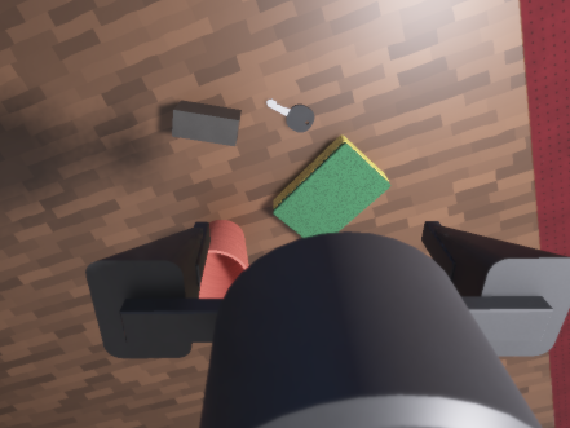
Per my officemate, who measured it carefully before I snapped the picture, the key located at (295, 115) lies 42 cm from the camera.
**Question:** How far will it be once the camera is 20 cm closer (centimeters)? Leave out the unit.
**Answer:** 22

